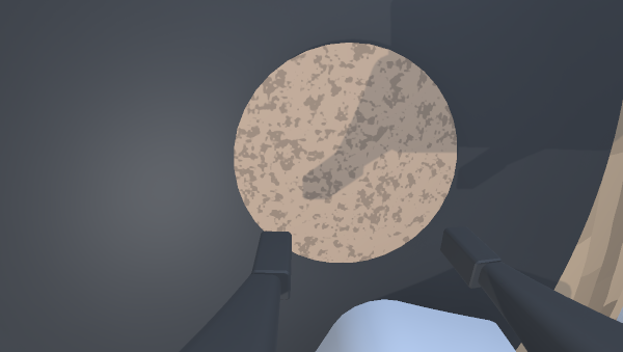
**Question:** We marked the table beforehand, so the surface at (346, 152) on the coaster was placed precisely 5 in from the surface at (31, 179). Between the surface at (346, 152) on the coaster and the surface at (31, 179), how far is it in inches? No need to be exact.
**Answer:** 5 in

